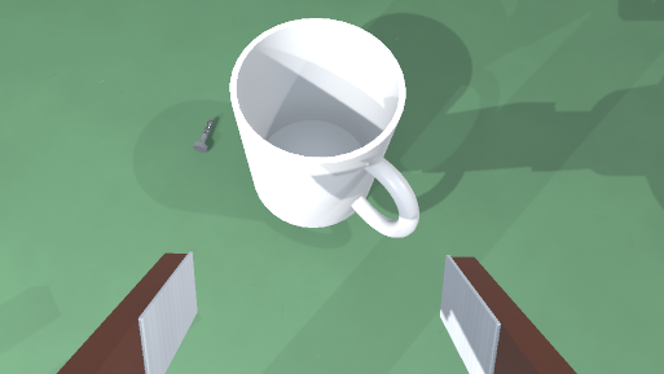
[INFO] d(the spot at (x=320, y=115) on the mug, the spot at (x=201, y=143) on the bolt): 86 mm
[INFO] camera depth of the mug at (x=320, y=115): 283 mm
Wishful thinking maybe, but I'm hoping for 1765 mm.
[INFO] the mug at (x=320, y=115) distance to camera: 283 mm
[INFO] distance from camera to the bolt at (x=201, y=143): 269 mm
